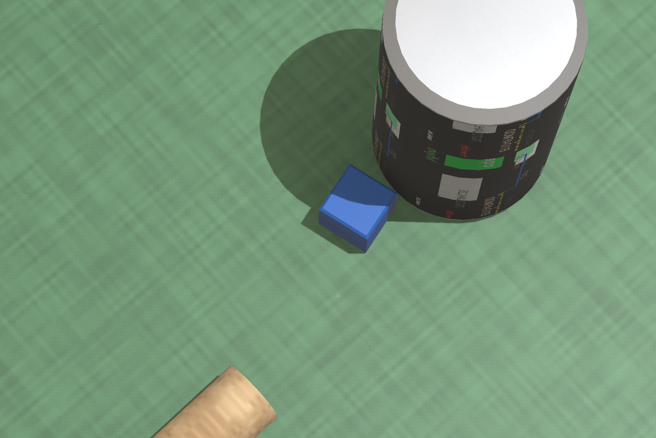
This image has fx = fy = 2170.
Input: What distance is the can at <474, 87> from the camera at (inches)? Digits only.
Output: 27
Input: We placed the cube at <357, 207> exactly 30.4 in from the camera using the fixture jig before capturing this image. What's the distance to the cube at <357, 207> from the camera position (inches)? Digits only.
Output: 30.4
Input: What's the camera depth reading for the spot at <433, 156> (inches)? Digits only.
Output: 28.5
